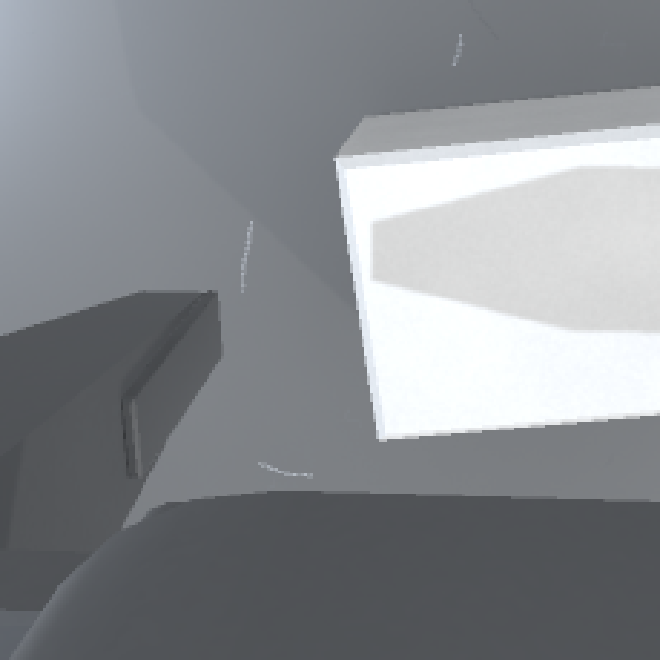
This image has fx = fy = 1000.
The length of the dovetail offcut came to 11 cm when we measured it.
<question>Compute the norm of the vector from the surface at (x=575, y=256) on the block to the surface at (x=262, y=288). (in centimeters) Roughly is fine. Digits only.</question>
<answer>6</answer>
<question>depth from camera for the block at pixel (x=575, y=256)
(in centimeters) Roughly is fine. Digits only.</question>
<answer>13</answer>
